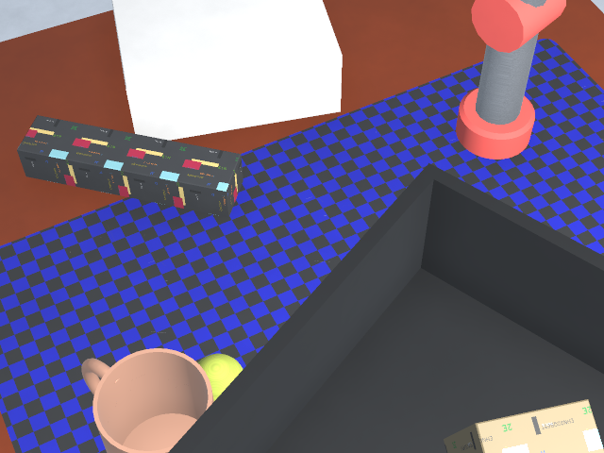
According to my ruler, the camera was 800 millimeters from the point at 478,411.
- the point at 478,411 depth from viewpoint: 800 millimeters
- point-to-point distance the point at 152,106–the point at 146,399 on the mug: 305 millimeters
